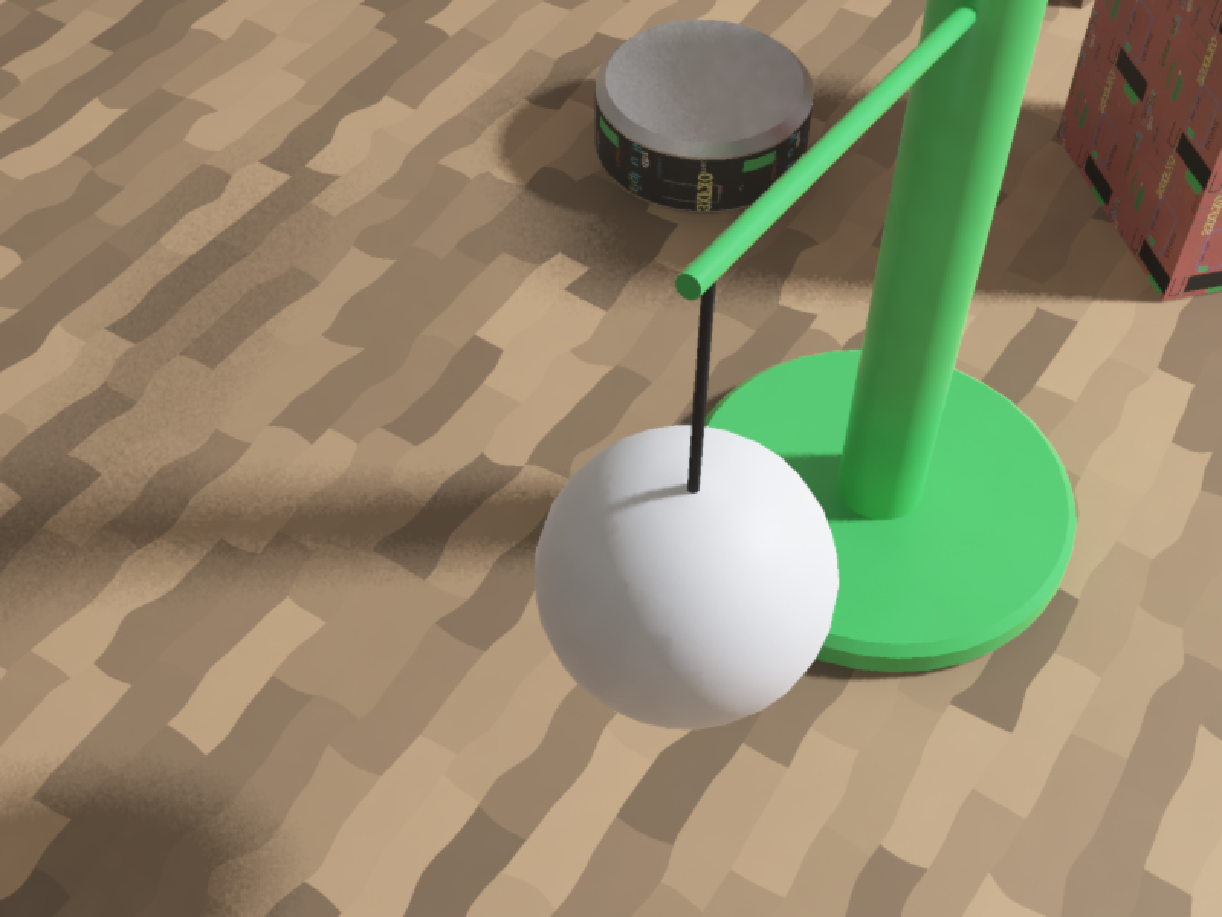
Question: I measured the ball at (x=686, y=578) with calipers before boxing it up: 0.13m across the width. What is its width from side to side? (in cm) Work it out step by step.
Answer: True size = 13.0 cm (your figure)
Answer: 13.0 cm
